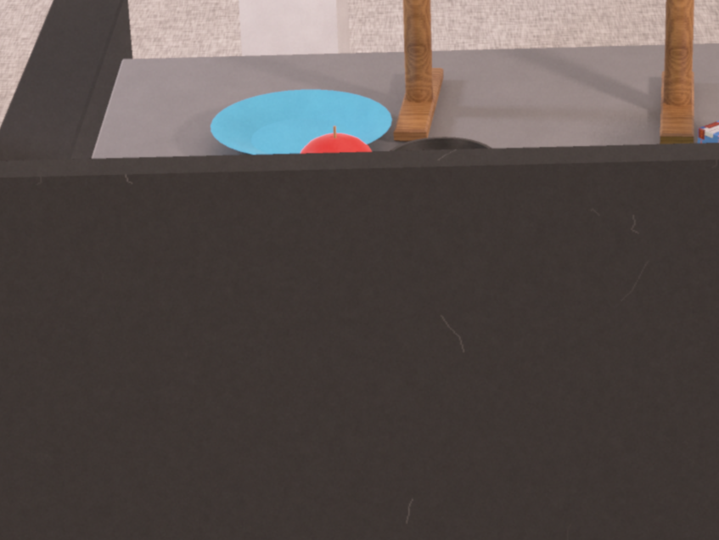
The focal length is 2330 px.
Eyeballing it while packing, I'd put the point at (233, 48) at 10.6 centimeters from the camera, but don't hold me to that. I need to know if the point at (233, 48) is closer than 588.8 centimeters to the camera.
yes
